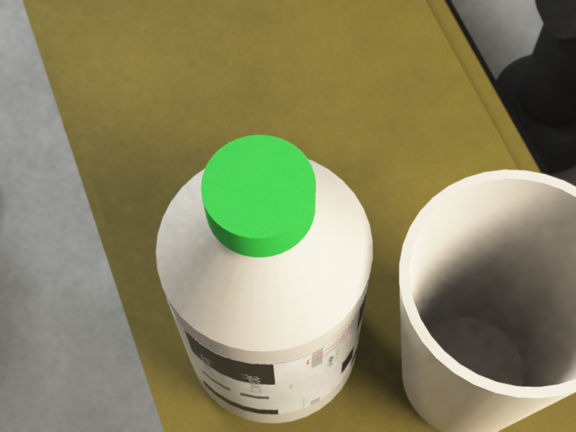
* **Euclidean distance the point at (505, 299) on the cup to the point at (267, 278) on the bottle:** 12 centimeters
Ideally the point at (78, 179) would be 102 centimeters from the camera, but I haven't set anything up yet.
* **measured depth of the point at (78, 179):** 58 centimeters
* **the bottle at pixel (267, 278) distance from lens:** 26 centimeters
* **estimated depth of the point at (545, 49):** 51 centimeters
